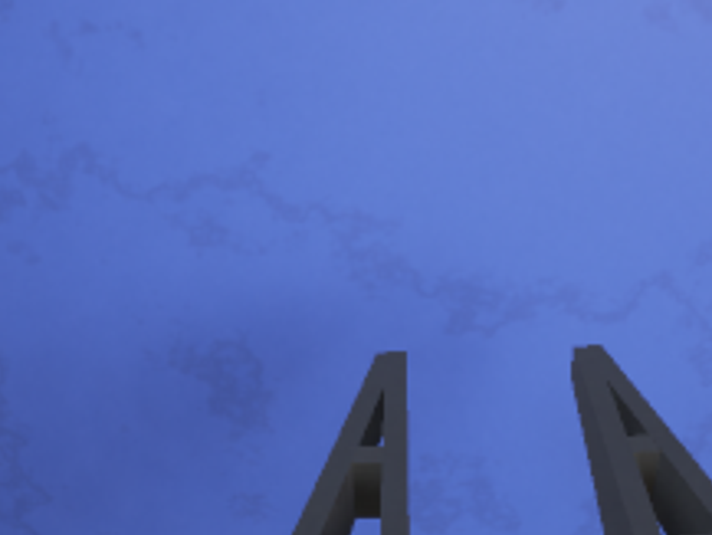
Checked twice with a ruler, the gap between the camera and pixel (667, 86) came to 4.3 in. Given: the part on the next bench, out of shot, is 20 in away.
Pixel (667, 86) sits 4.3 in from the camera.
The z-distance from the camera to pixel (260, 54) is 4.3 in.
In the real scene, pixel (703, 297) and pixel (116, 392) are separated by 3.4 in, point to point.
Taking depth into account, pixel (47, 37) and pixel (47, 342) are 1.9 in apart.
